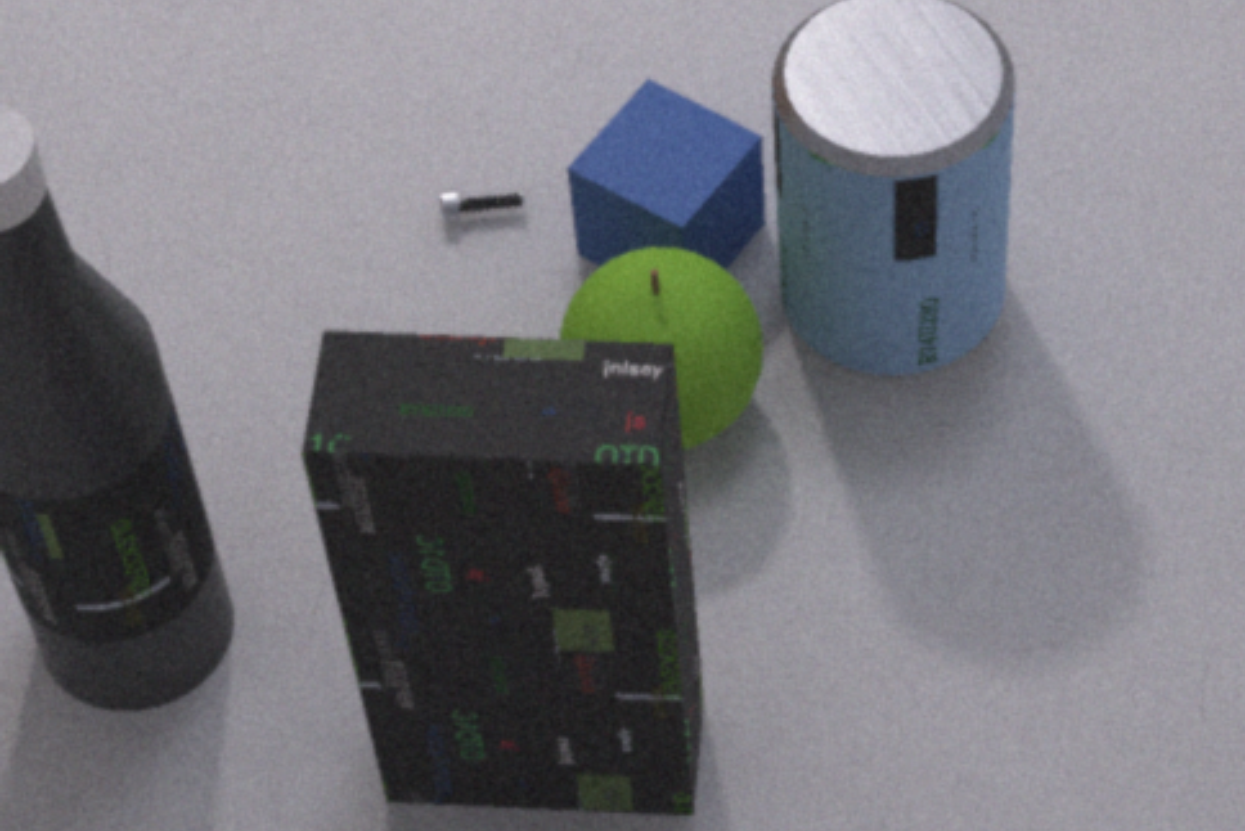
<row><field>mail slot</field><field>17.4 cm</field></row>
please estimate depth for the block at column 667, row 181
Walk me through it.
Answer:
True span ≈ 6.4 cm
Edge pixels: (569, 172), (762, 176)
Span in pixels = √((762 - 569)² + (176 - 172)²) = 193 px
Focal length ≈ 3430 px
Distance = focal length × true span / span in pixels = 3430 × 6.4 / 193 = 113.7 cm
